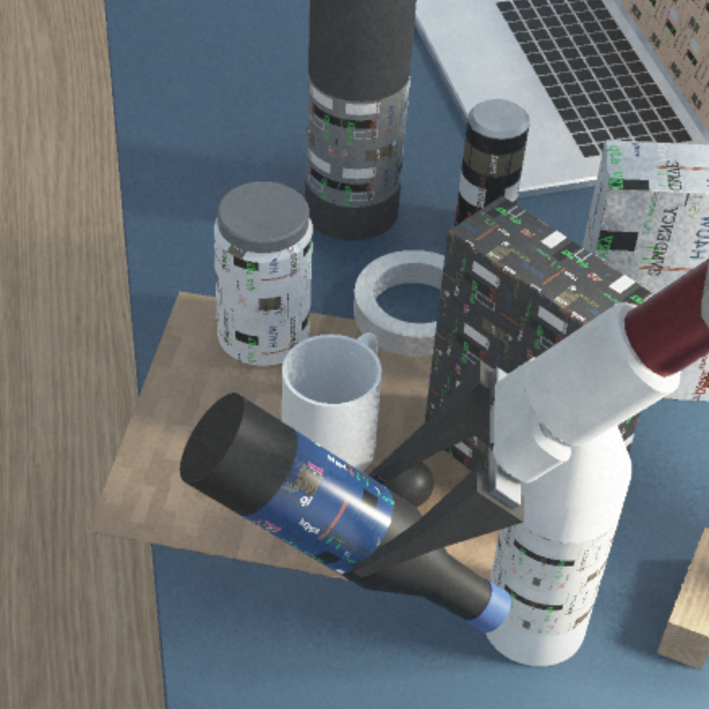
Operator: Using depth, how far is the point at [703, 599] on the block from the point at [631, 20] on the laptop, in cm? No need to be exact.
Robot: About 76 cm.
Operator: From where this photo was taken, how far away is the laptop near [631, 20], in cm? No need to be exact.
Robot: That's 166 cm.
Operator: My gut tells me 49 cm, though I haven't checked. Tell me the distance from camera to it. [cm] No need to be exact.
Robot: Estimated at 166 cm.
